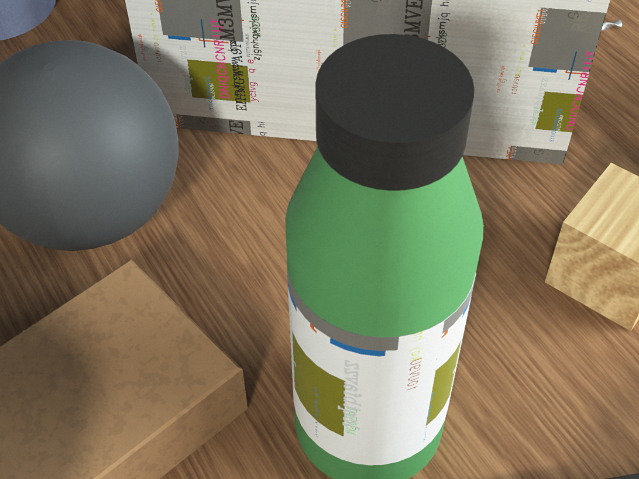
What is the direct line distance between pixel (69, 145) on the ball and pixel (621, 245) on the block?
16.4 cm.
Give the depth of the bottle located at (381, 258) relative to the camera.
19.4 cm.
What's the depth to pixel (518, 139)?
34.1 cm.
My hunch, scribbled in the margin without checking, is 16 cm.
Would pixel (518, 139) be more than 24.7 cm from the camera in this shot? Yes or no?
Yes.
